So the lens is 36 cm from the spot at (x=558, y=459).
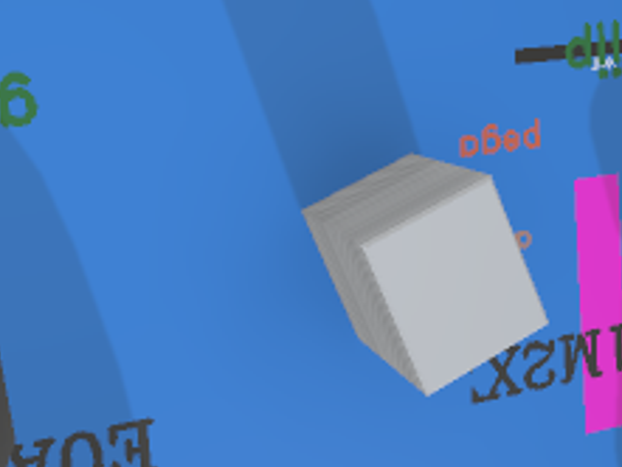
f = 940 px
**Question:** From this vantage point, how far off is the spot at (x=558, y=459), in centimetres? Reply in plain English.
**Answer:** The depth is 36 cm.

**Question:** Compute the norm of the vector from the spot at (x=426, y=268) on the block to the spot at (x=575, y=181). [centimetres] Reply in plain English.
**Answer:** It comes to 10.3 cm.

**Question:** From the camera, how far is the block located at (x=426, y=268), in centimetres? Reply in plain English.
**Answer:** The camera is 26.4 cm from the block located at (x=426, y=268).

